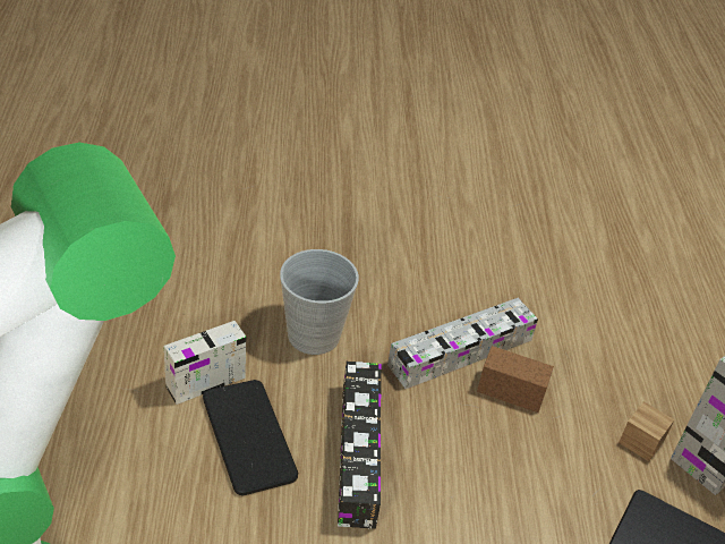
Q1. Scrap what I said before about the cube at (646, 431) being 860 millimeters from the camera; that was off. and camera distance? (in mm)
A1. 1106

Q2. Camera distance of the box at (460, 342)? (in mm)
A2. 1178

